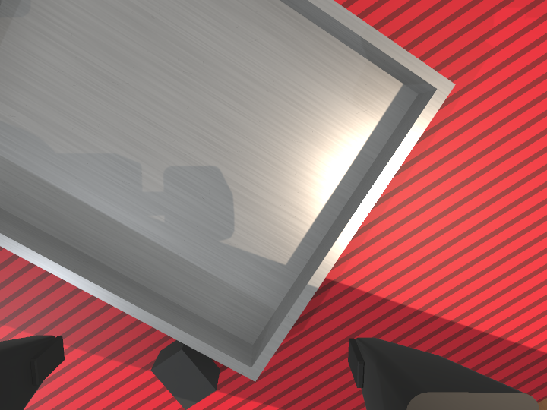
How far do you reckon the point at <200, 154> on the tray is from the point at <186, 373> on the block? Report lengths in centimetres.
approx. 15.3 centimeters
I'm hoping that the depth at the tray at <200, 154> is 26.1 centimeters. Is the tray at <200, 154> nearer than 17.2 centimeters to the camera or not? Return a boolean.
false
